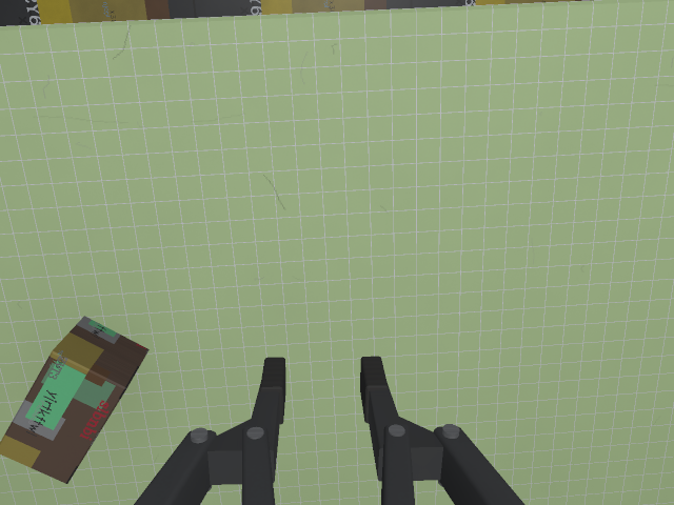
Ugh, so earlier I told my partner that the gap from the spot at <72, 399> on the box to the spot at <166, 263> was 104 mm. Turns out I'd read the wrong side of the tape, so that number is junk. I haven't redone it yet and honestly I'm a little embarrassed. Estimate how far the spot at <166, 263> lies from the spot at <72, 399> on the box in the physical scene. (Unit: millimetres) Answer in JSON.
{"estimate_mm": 78}
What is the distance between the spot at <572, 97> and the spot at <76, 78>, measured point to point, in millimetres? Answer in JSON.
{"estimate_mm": 238}
